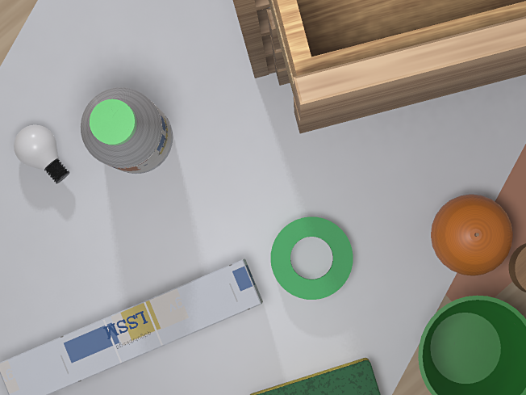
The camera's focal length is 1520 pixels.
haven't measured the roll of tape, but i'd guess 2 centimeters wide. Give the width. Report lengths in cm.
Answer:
6.1
